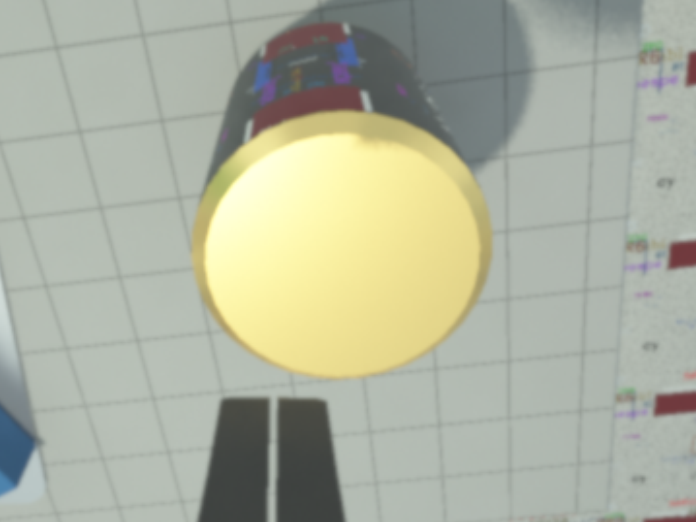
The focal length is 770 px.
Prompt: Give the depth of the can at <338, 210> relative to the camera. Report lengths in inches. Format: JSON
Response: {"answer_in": 7.1}

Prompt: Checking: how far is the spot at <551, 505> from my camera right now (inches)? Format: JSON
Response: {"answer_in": 15}

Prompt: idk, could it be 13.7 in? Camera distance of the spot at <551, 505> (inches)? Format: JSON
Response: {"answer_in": 15}

